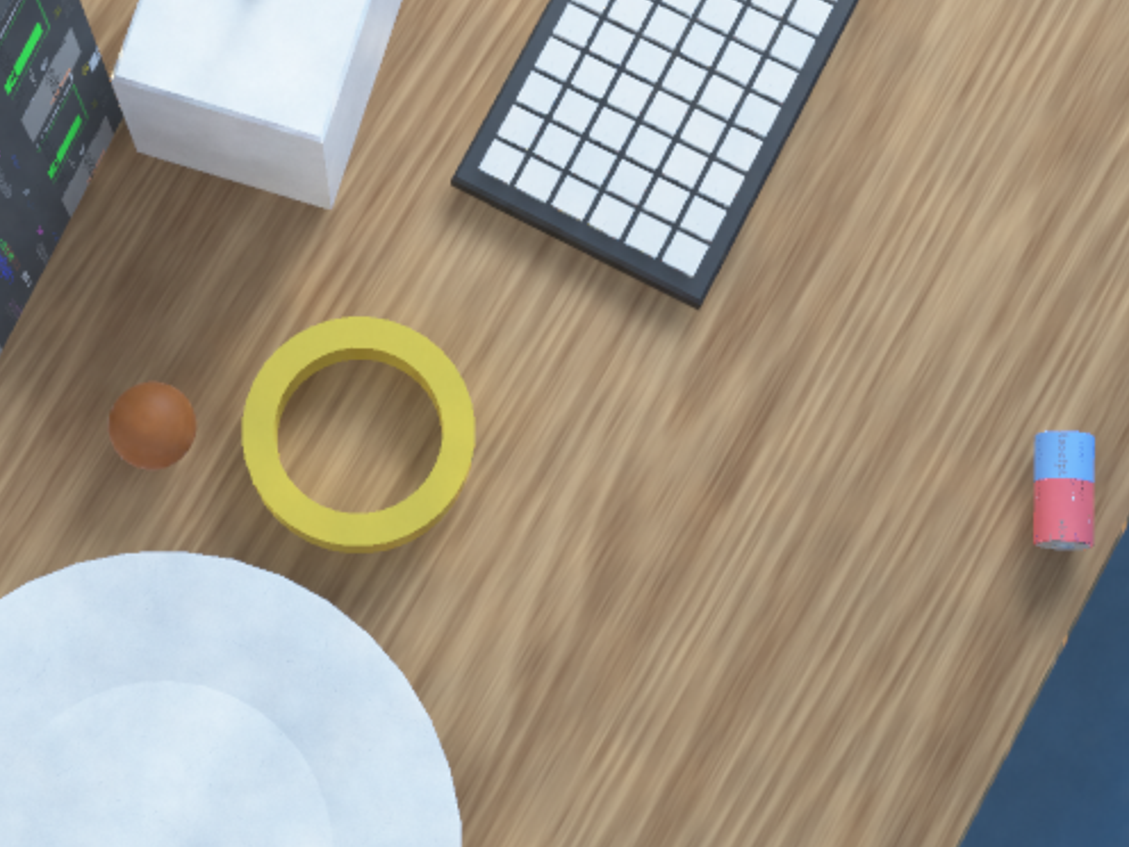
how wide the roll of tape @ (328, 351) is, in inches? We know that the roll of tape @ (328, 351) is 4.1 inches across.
4.1
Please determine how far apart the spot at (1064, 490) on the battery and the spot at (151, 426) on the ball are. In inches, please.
16
